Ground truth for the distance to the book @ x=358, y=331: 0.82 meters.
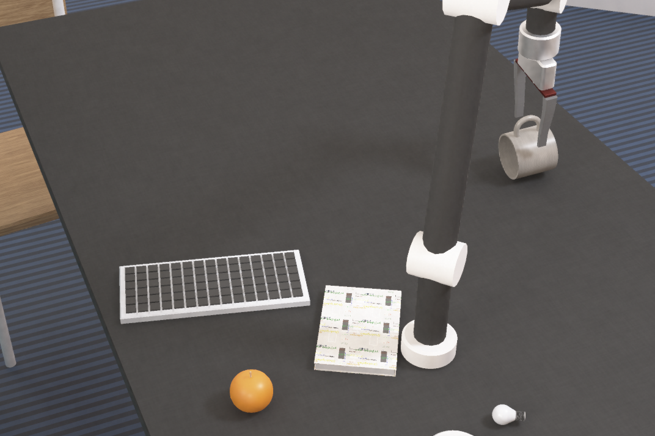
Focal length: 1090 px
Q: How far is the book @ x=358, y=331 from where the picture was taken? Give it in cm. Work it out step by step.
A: Depth = 82.0 cm, as given
So the depth is 82.0 cm.
